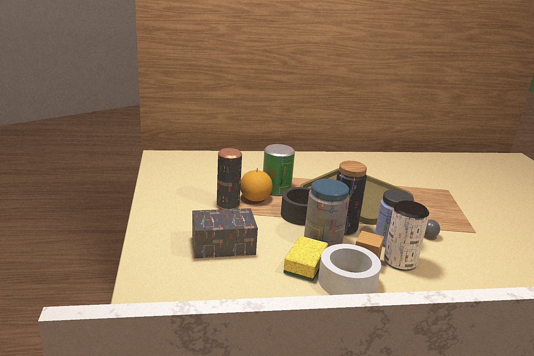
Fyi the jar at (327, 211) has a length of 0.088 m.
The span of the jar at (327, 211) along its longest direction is 0.088 m.
